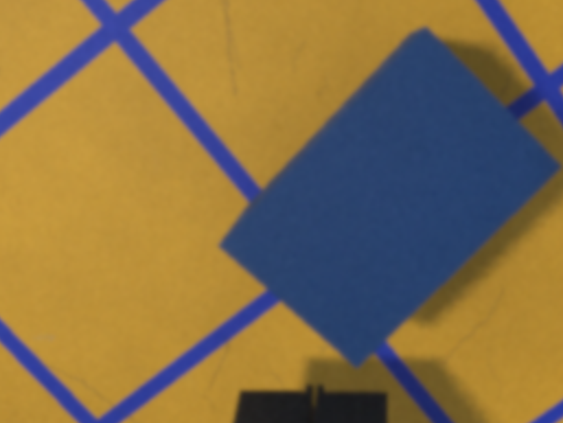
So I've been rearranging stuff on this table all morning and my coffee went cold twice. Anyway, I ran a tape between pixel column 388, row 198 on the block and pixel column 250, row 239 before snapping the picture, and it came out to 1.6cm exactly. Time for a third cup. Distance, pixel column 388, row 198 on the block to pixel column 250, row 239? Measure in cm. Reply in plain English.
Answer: I'll go with the given 1.6cm.
